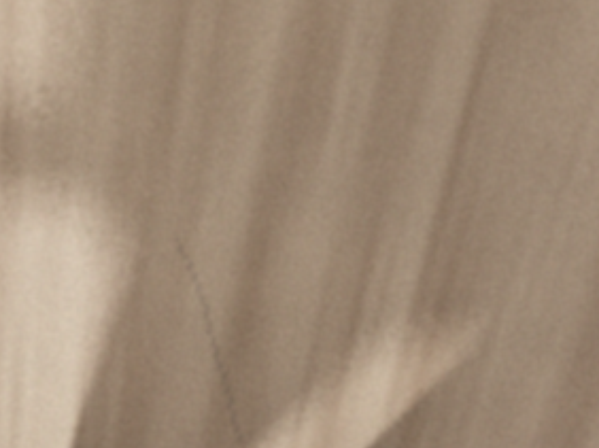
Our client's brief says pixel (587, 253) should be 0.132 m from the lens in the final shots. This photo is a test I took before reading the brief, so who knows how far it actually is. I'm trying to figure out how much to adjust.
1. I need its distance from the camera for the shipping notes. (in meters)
approx. 0.098 m
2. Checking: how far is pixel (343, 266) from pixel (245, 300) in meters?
approx. 0.011 m
